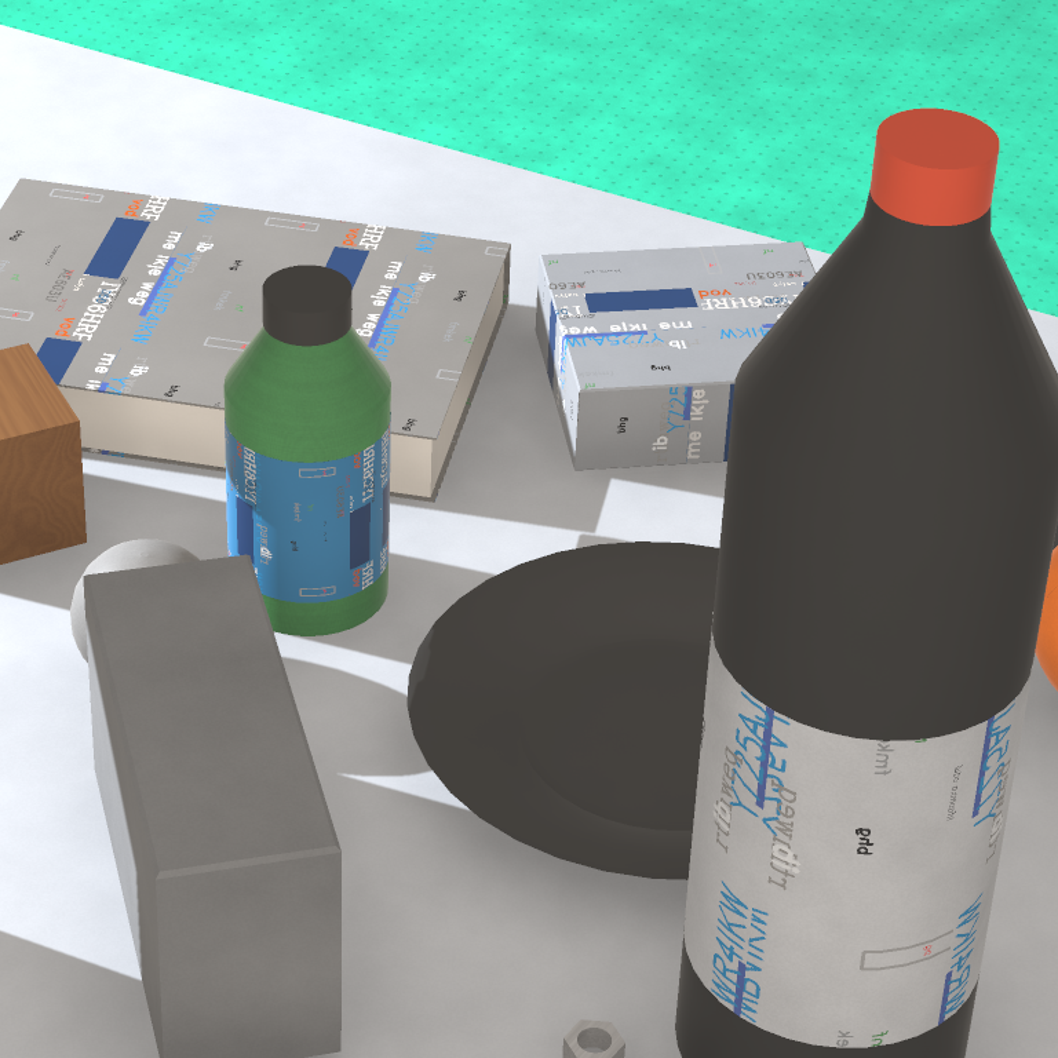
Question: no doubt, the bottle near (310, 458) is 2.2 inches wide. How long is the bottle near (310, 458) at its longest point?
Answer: It's 5.3 inches long.

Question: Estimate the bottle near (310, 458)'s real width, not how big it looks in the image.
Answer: 2.2 inches wide.

